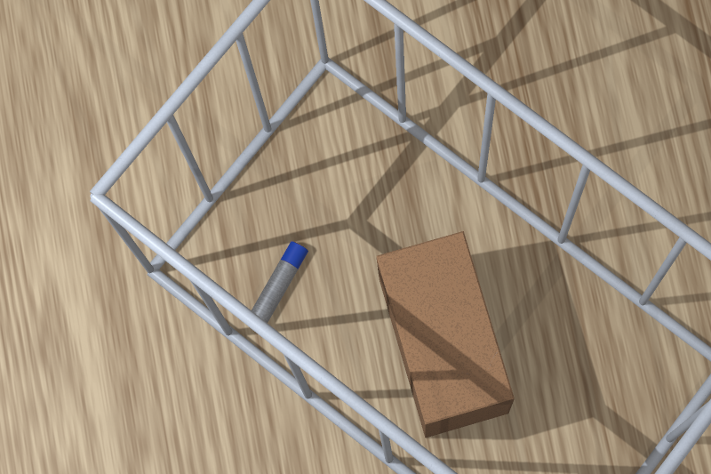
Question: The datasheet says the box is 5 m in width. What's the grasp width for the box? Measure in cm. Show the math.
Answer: 5 m can't be right, so I'll go by the picture.
Depth ≈ 88.1 cm
Edges: (399, 347), (490, 320)
Apparent span = √((490 − 399)² + (347 − 320)²) = 95 px
Focal length ≈ 1830 px
True span = depth × apparent span / focal length = 88.1 × 95 / 1830 = 4.6 cm
